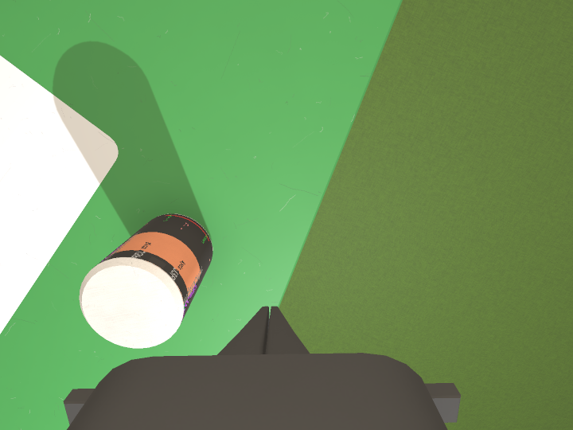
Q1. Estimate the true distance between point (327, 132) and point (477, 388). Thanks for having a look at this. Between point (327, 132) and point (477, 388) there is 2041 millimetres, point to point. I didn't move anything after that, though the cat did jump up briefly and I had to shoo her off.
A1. 2041 millimetres.

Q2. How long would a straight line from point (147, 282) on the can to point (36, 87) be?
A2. Around 252 millimetres.

